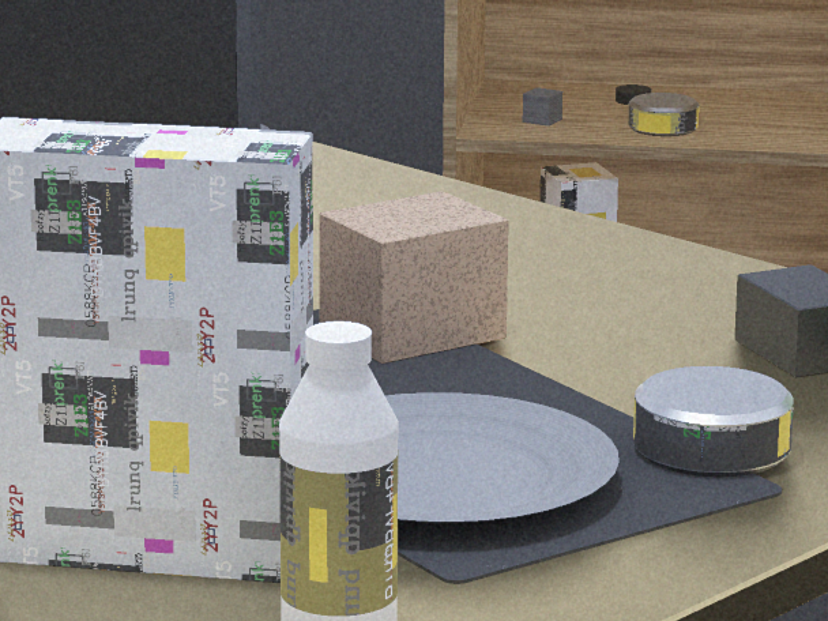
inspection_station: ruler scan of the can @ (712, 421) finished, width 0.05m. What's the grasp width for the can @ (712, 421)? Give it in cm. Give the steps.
Physical size ≈ 5.0 cm (from the question)
Answer: 5.0 cm
